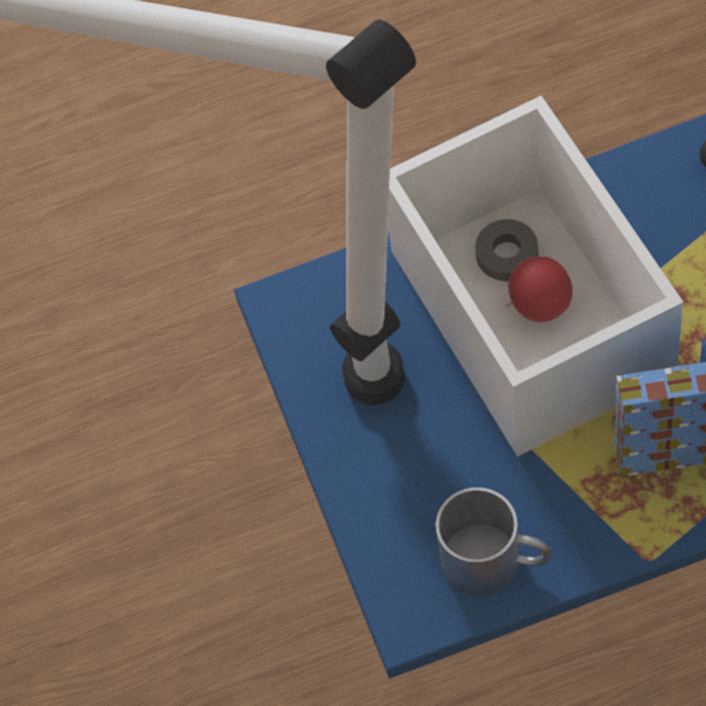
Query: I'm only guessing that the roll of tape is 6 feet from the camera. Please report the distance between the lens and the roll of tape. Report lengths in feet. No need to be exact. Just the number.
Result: 8
